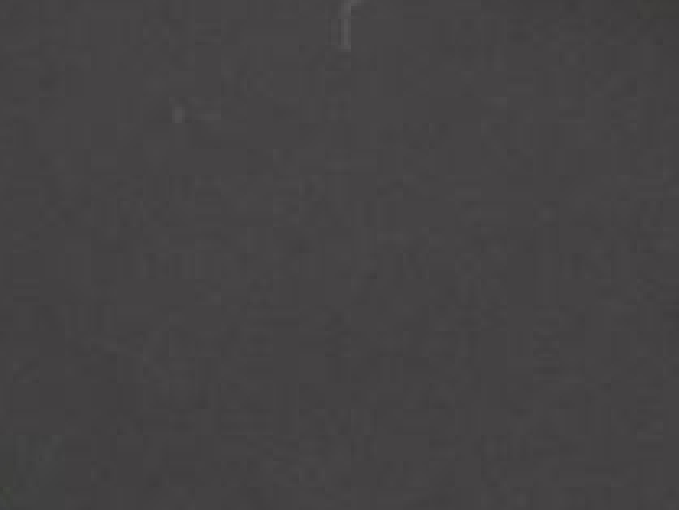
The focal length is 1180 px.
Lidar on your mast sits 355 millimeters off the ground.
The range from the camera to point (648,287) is 148 millimeters.
